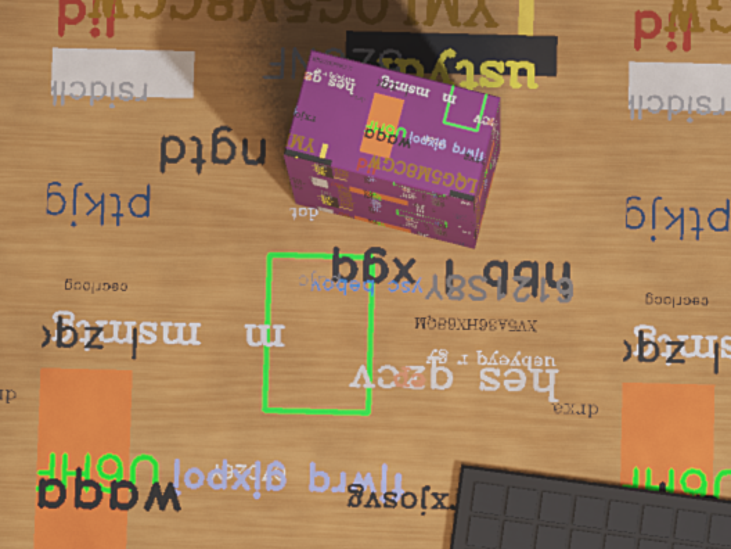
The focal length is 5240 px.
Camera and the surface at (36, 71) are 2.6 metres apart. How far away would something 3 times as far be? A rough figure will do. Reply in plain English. That comes to 7.8 metres.
